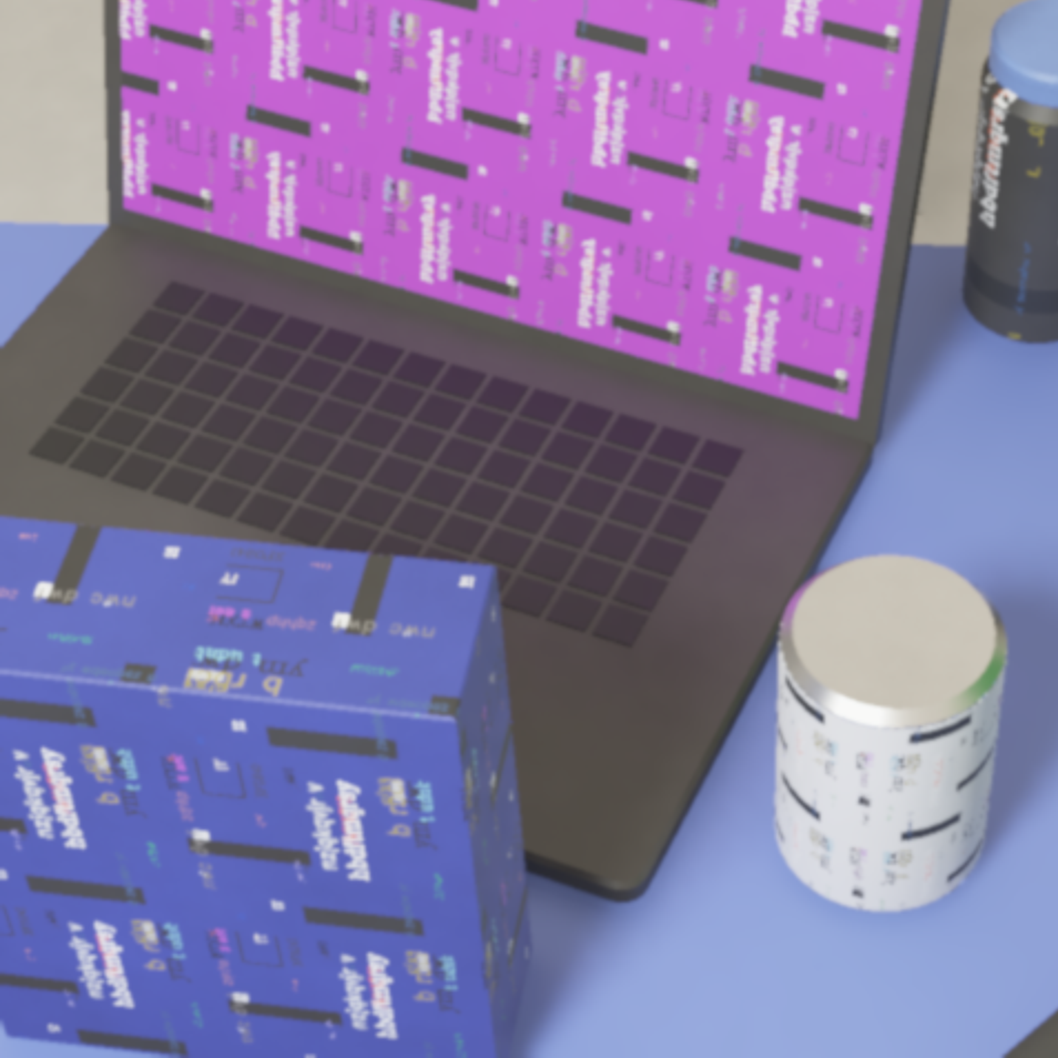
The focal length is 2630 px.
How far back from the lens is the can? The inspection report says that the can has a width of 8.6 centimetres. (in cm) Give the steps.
True span = 8.6 cm (as stated)
Edge pixels: (777, 730), (994, 735)
Span in the image = sqrt((994 - 777)**2 + (735 - 730)**2) = 217 px
Depth = focal length * true span / span in the image = 2630 * 8.6 / 217 = 104.2 cm
